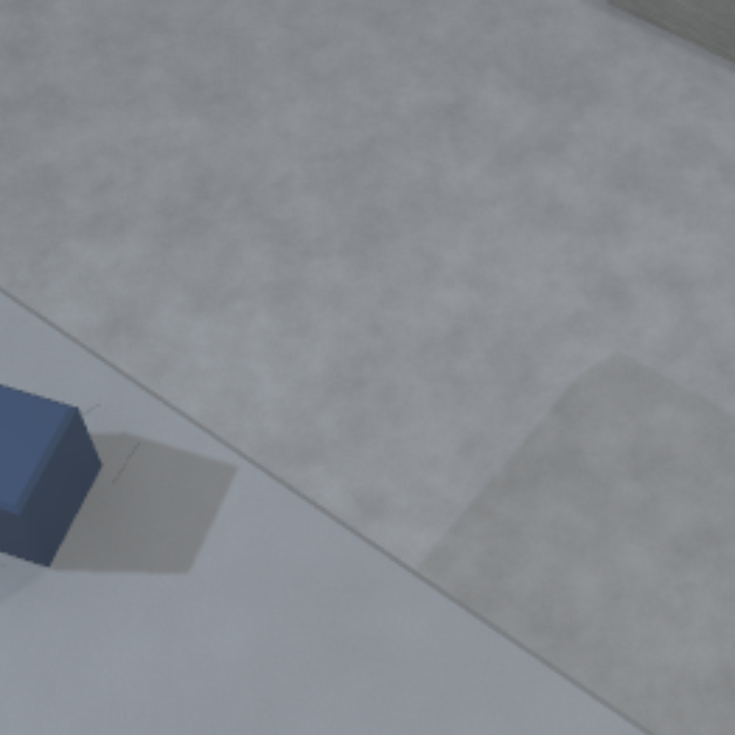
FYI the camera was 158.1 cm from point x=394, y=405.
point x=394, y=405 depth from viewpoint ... 158.1 cm.
